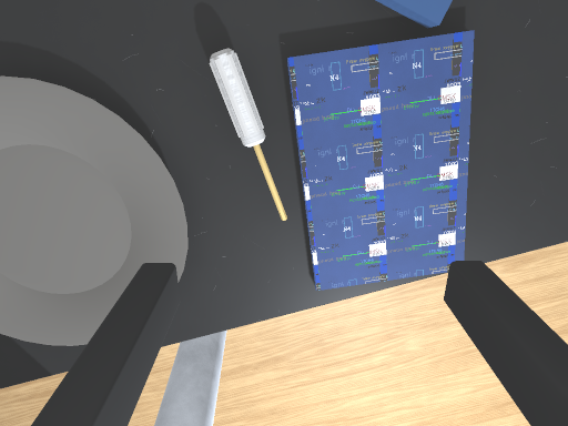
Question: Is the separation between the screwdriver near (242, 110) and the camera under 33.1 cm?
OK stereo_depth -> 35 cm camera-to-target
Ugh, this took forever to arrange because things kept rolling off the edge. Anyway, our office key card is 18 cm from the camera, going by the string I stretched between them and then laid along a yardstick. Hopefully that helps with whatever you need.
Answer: no

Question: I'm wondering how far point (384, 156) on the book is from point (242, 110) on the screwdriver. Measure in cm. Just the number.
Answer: 15.3

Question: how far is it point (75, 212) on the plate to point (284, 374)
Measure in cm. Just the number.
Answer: 148.6

